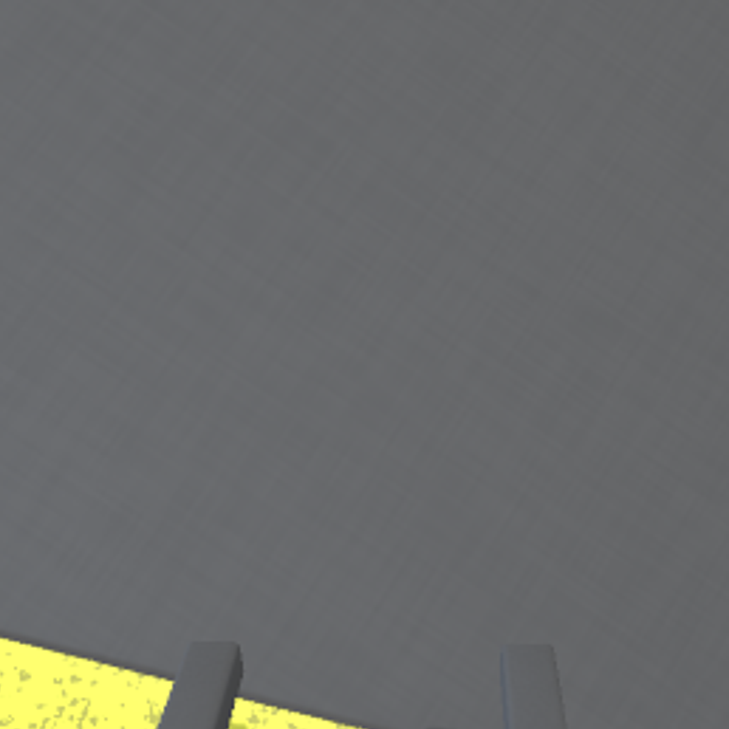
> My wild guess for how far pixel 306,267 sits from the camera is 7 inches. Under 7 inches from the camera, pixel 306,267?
no
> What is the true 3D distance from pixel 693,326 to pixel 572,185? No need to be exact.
around 2 inches
